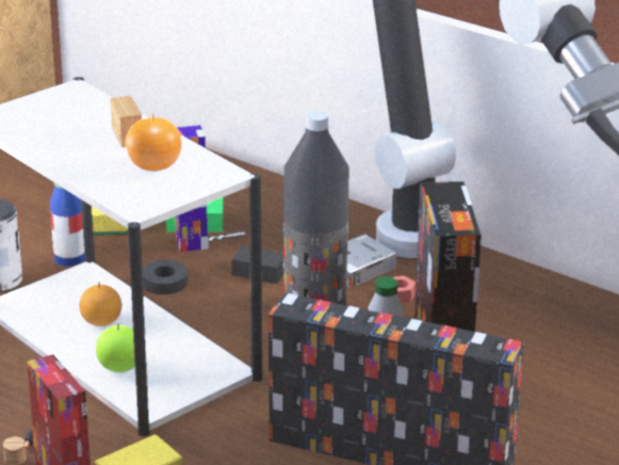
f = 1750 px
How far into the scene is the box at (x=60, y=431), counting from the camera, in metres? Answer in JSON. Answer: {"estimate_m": 2.02}
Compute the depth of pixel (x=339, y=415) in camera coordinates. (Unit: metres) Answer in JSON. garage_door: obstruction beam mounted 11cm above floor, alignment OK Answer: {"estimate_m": 2.14}
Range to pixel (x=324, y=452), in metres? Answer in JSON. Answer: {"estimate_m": 2.18}
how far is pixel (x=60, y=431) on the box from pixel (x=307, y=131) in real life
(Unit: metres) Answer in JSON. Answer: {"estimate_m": 0.54}
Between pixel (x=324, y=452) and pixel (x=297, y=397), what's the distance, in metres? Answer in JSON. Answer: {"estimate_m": 0.08}
